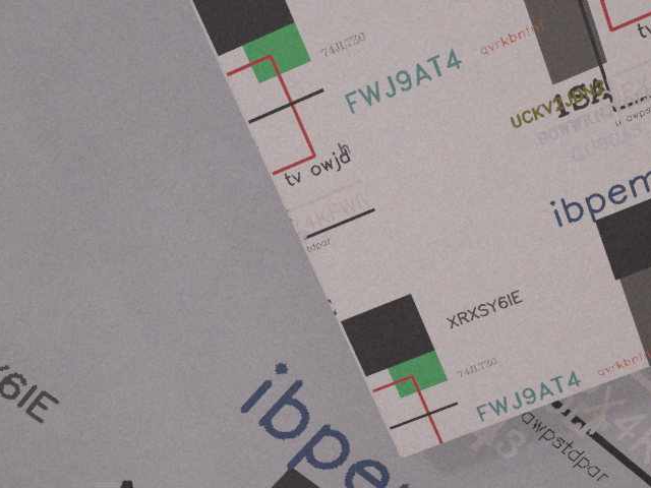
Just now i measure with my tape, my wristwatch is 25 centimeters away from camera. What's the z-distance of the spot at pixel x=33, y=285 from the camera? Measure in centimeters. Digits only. 28.4
